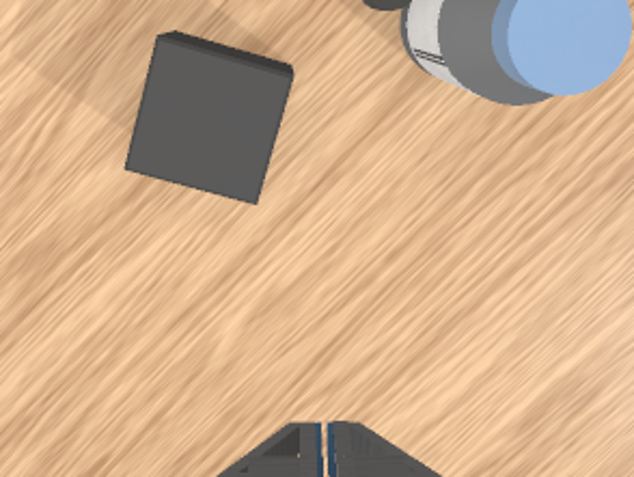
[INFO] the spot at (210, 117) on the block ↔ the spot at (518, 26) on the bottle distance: 104 mm
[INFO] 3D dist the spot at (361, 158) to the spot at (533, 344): 112 mm
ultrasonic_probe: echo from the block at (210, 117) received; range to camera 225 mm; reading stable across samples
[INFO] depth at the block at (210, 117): 225 mm
